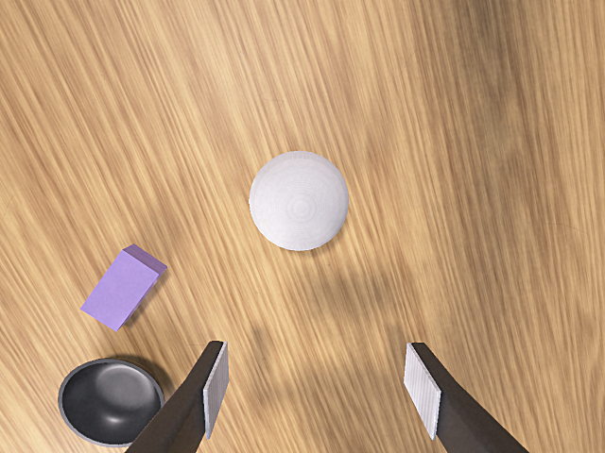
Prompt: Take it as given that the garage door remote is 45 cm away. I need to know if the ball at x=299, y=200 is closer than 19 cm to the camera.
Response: yep

